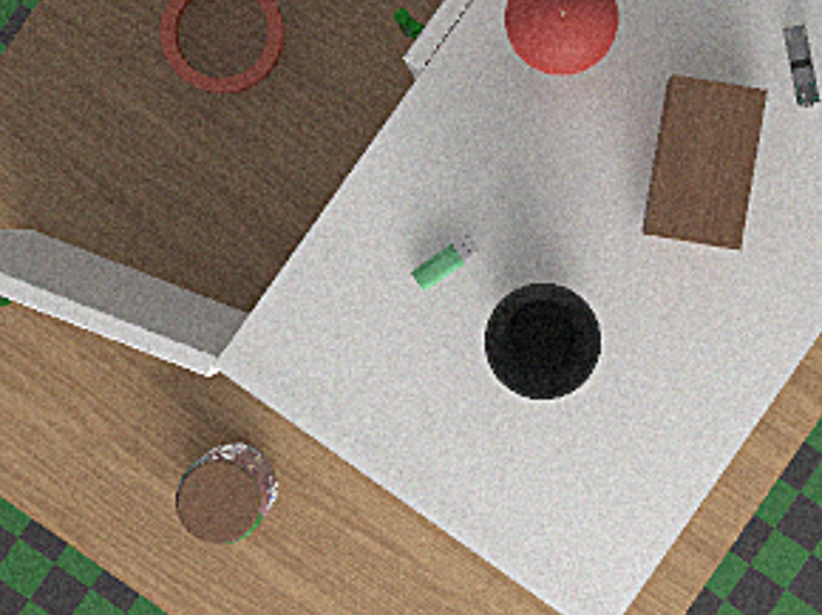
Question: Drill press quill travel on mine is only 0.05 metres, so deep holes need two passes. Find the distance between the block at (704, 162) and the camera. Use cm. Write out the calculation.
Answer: Physical span ≈ 9.8 cm
Opposite edges: (691, 242), (717, 83)
Span in the image = √((717 - 691)² + (242 - 83)²) = 161 px
Focal length ≈ 2400 px
Depth = focal length × physical span / span in the image = 2400 × 9.8 / 161 = 146.1 cm
